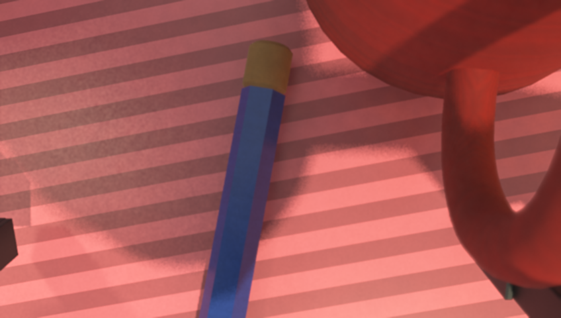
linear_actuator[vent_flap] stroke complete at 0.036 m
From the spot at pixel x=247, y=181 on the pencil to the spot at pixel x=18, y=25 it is 0.08 m.
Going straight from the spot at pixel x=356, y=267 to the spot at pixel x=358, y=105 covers 0.04 m.
